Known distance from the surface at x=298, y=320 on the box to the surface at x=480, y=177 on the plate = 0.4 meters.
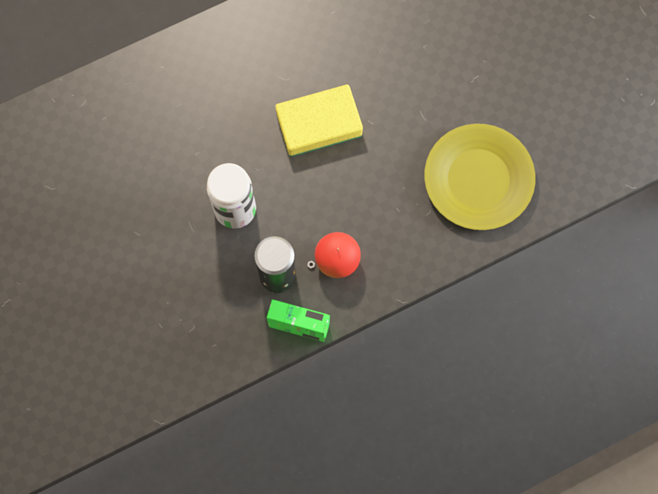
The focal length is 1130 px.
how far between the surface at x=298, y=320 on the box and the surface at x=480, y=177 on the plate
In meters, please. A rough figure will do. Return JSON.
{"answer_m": 0.4}
